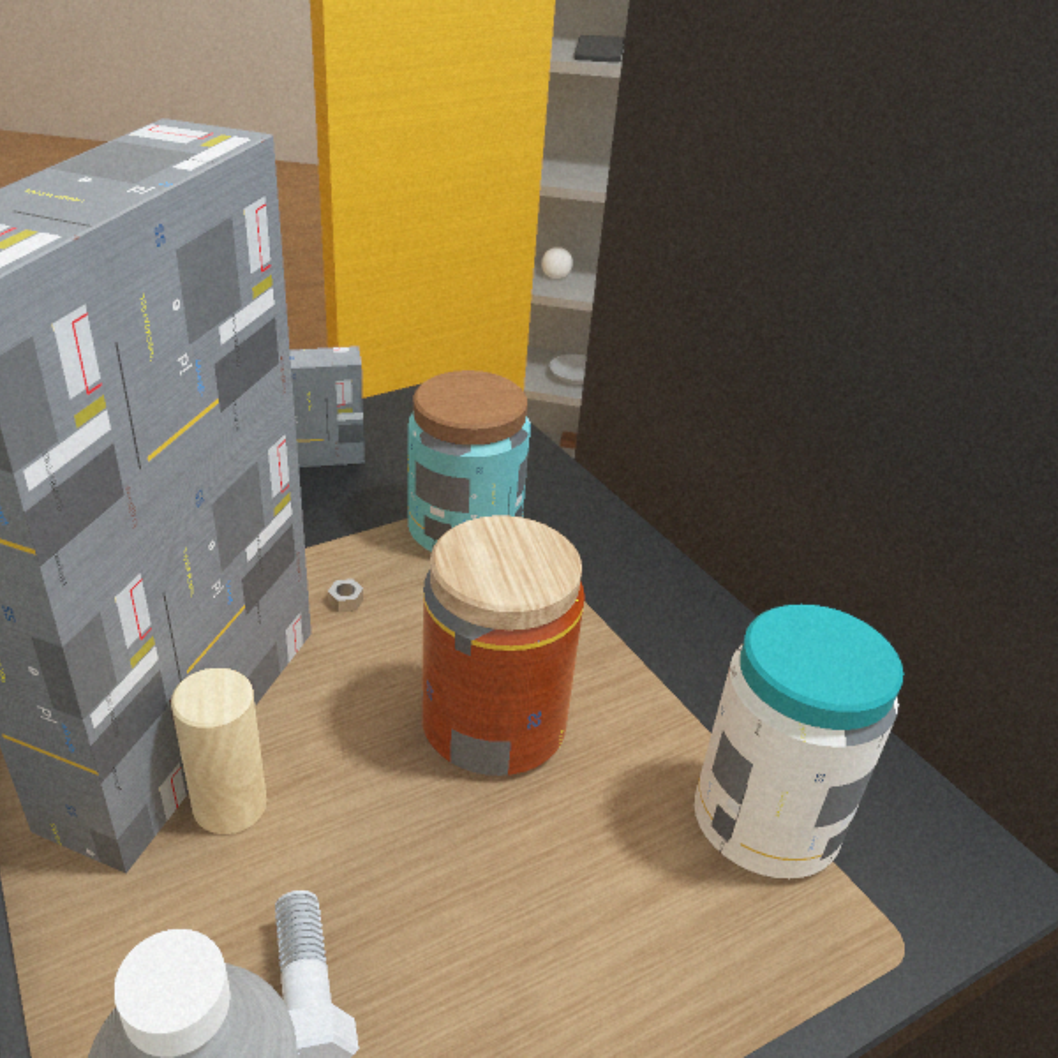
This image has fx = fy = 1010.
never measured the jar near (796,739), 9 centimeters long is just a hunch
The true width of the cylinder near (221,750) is 4 centimeters.
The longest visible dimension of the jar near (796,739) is 13 centimeters.
